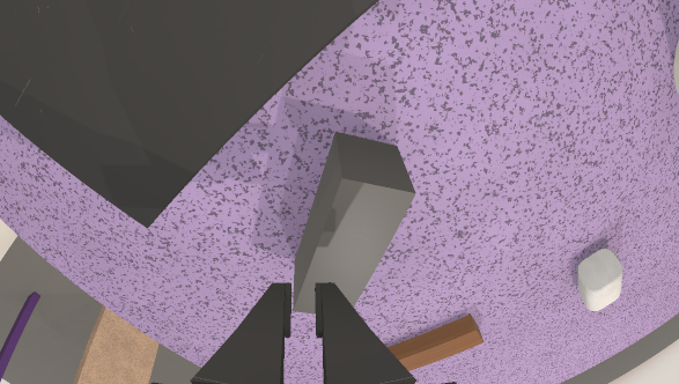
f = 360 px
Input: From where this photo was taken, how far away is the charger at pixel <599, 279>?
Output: It's roughly 19.3 centimeters from the lens.
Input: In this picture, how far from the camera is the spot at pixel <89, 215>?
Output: 15.7 centimeters, roughly.
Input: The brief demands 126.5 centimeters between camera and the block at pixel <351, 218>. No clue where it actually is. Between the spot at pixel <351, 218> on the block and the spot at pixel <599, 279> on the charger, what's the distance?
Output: Around 19.2 centimeters, point to point.
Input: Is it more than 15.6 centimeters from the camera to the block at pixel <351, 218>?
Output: nope
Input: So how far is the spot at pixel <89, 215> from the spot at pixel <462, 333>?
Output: About 24.5 centimeters apart.
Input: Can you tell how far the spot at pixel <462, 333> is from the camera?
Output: The camera is 22.6 centimeters from the spot at pixel <462, 333>.
